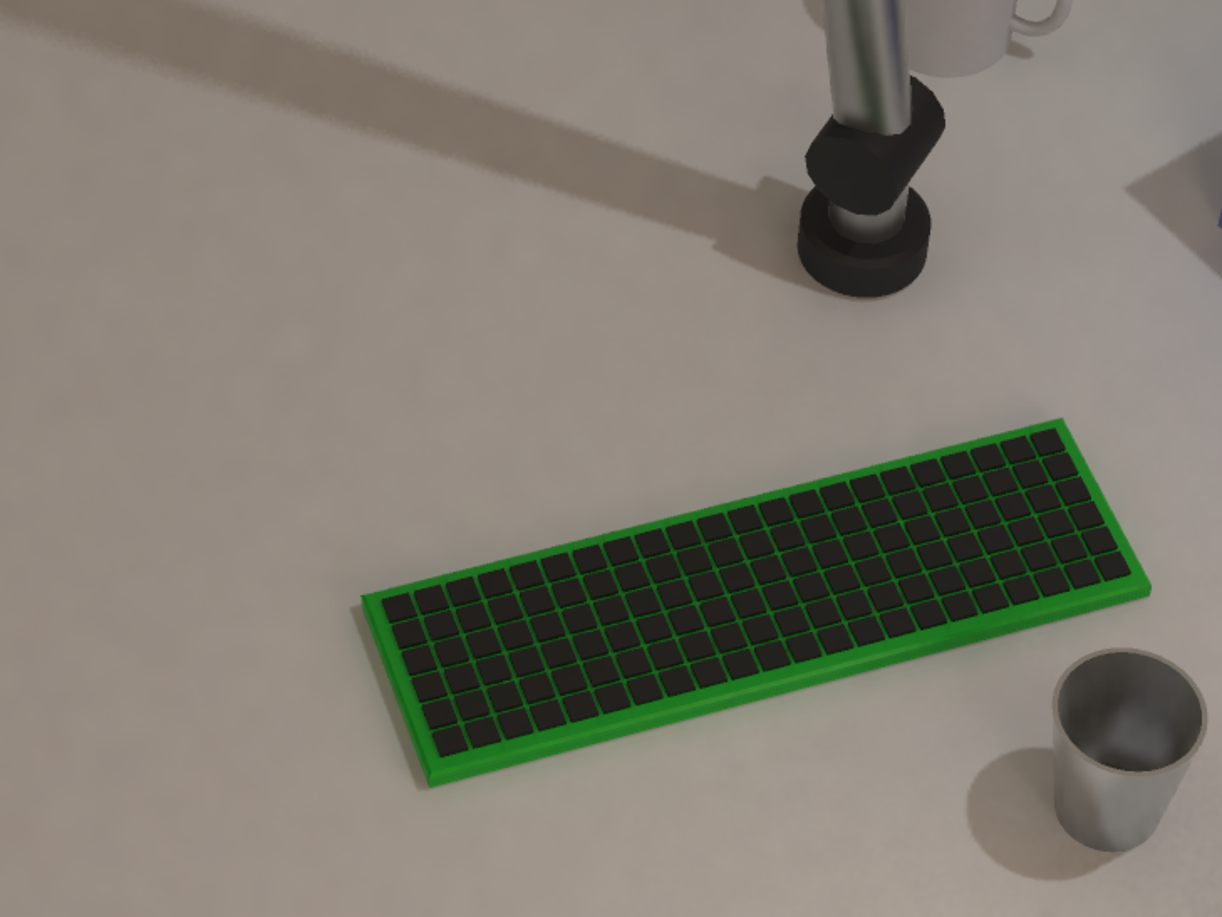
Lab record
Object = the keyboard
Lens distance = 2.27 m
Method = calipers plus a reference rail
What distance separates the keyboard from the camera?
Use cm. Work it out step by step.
Distance from the camera = 227.0 cm (given)
There's nothing to calculate: the depth is 227.0 cm.
